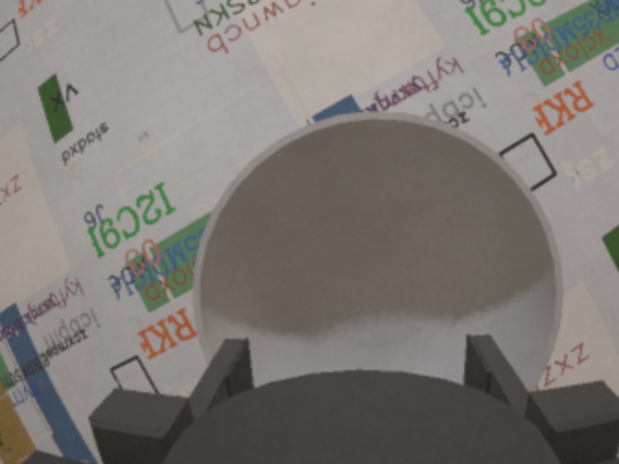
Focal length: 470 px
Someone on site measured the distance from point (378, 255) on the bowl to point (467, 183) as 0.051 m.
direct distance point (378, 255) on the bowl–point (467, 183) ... 0.051 m
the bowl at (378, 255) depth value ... 0.206 m
